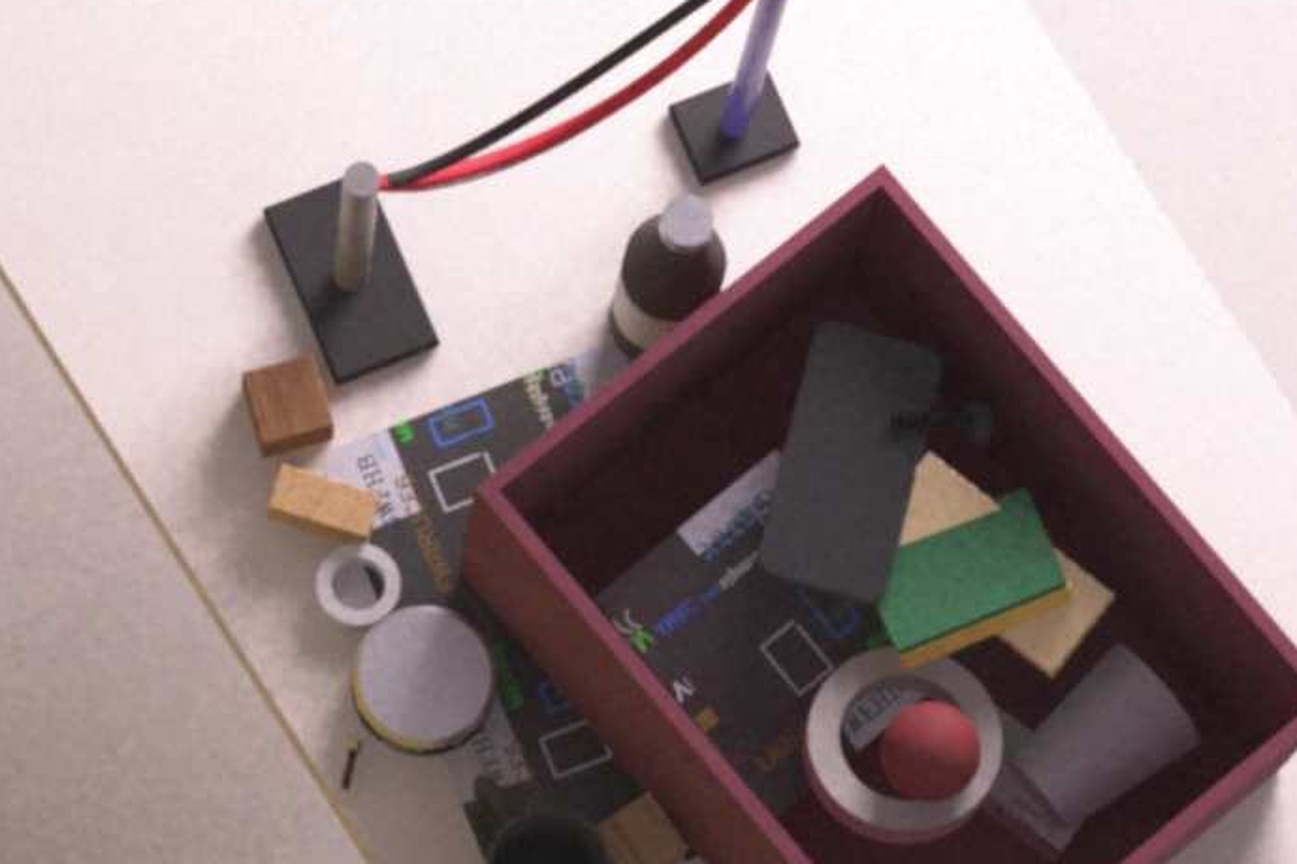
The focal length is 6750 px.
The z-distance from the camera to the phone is 384 cm.
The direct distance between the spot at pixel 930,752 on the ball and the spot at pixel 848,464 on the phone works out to 18 cm.
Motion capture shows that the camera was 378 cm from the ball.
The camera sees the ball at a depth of 378 cm.
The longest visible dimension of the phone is 16 cm.
